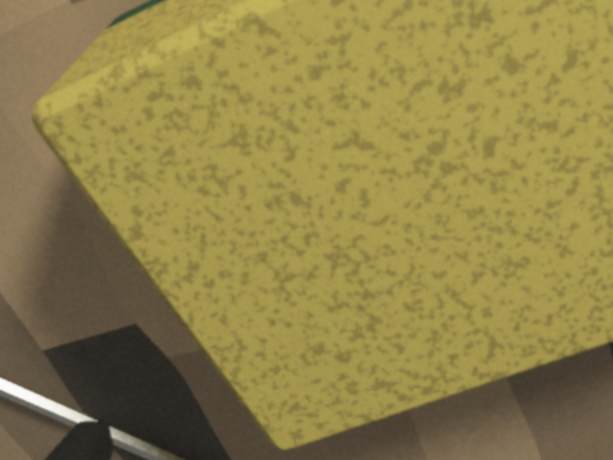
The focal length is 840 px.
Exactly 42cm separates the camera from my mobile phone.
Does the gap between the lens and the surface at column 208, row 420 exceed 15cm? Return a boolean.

True

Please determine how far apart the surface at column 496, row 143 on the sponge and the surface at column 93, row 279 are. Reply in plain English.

Measured in 3D, the distance from the surface at column 496, row 143 on the sponge to the surface at column 93, row 279 is 10cm.

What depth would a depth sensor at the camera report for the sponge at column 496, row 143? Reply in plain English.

Seen from the camera, the sponge at column 496, row 143 lies at a depth of 11cm.

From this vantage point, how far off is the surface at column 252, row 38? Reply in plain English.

The surface at column 252, row 38 sits 10cm from the camera.

